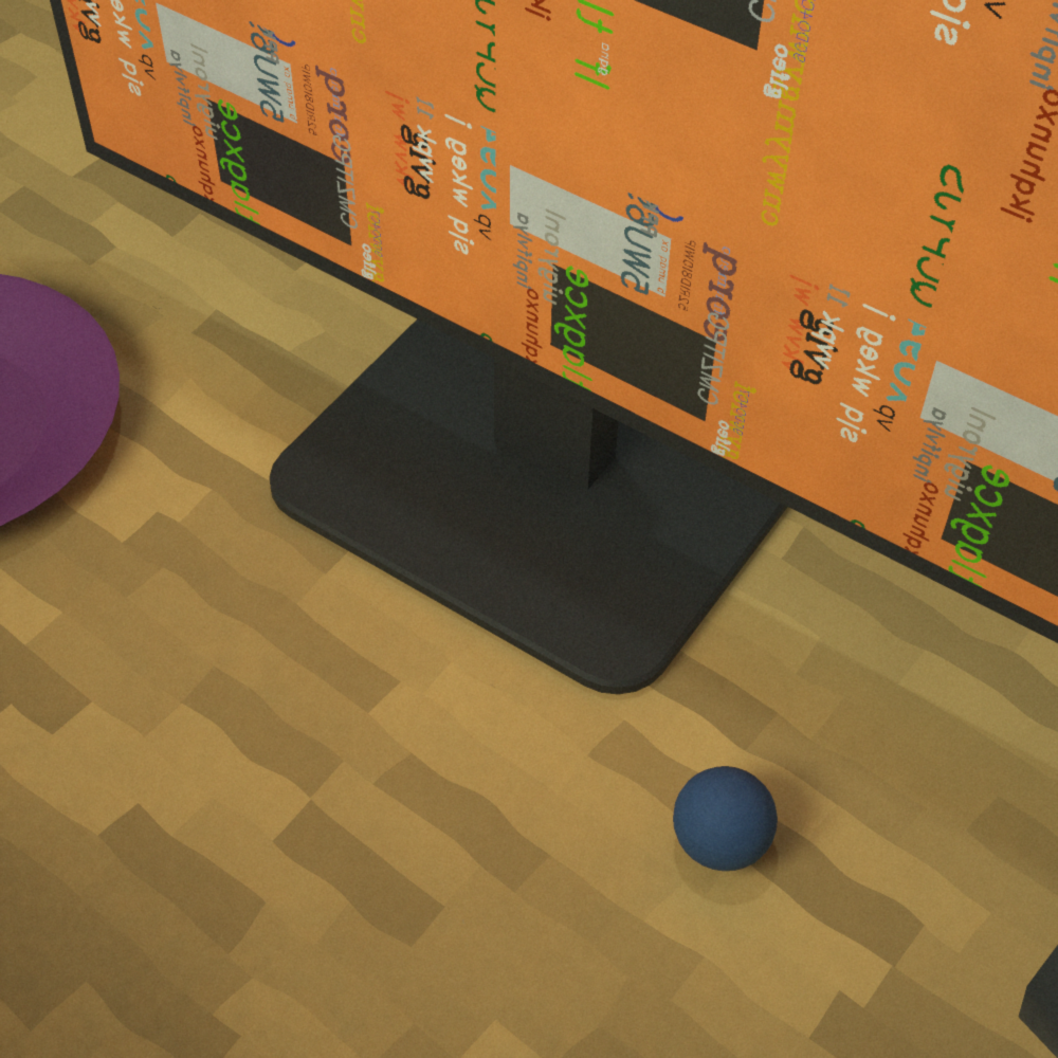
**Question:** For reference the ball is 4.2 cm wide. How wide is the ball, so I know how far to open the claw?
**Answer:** 4.2 cm.

